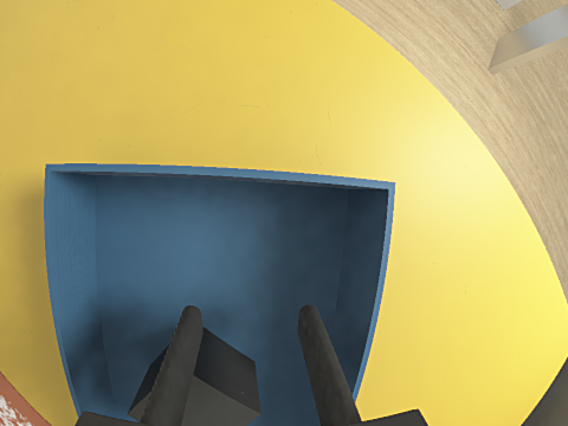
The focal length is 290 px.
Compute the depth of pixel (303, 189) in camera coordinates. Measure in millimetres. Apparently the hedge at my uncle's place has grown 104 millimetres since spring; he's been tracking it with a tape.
147 millimetres
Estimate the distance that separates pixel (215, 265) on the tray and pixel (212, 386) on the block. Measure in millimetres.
62 millimetres
